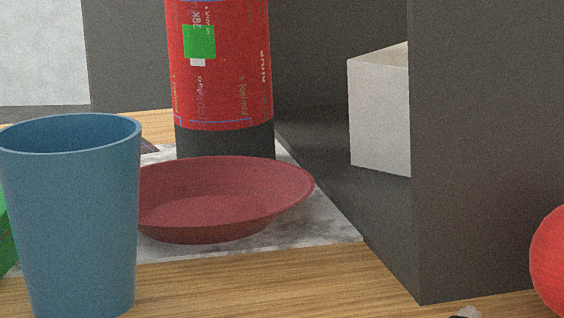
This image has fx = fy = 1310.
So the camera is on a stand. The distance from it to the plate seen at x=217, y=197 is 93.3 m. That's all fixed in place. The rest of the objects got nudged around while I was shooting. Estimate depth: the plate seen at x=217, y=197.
93.3 m can't be right. It looks like about 93.3 cm.
